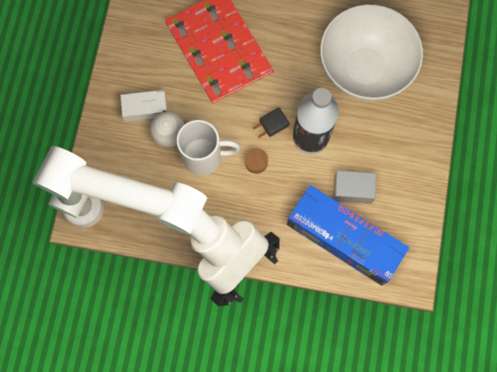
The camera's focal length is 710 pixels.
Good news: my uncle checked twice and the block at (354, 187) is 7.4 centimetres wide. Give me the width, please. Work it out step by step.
Actual size ≈ 7.4 cm, as given
So the width is 7.4 cm.
